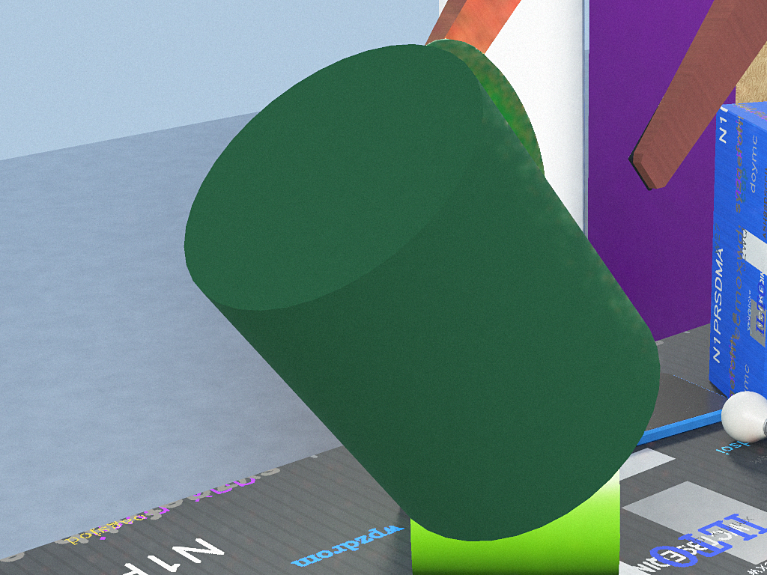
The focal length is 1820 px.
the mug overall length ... 11 cm
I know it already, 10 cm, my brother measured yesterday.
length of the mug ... 10 cm
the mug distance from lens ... 32 cm
